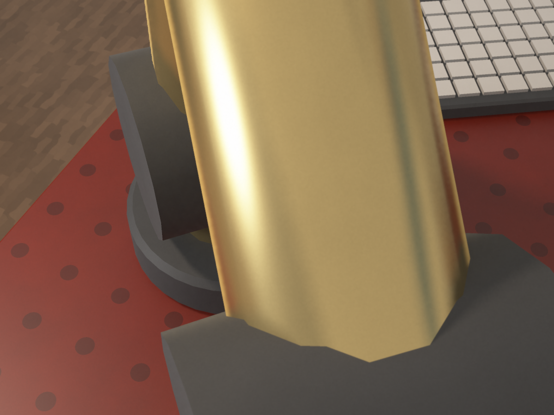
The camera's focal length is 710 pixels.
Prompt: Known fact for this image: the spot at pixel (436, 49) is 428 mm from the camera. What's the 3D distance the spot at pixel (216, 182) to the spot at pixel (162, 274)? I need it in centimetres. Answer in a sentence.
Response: I get 16.9 centimeters.

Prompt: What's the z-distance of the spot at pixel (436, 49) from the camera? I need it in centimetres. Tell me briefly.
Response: 42.8 centimeters, going by the figure you gave.

